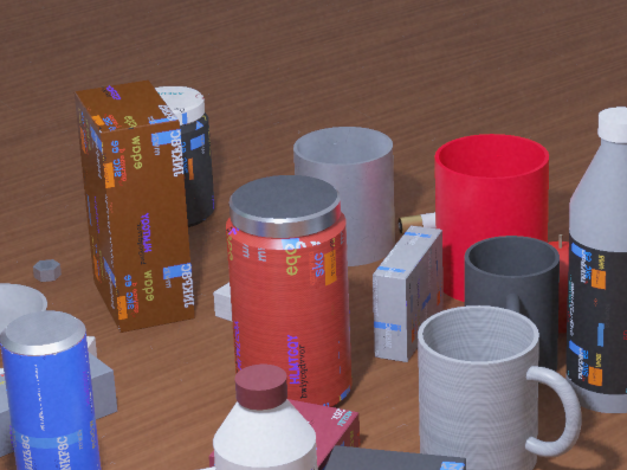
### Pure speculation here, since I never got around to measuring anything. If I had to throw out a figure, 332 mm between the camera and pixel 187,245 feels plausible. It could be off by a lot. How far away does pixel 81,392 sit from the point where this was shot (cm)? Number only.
111.4

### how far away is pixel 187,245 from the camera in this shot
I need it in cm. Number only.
136.9

